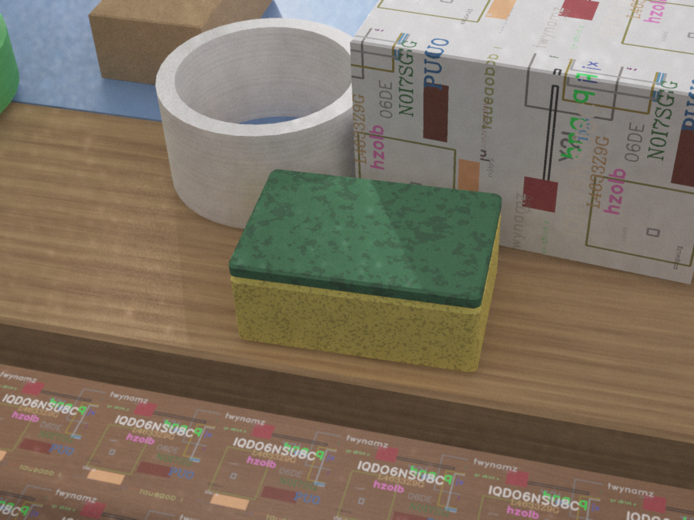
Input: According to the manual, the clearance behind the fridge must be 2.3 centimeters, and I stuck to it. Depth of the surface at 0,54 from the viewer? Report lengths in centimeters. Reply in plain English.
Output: It's roughly 52.7 centimeters from the lens.
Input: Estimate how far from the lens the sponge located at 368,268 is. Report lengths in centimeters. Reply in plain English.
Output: That's 39 centimeters.
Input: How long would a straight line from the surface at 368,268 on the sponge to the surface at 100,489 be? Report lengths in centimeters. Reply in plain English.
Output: I'd say 122.4 centimeters.
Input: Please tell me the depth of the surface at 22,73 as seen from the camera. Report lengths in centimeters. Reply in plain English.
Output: Somewhere near 56.7 centimeters.
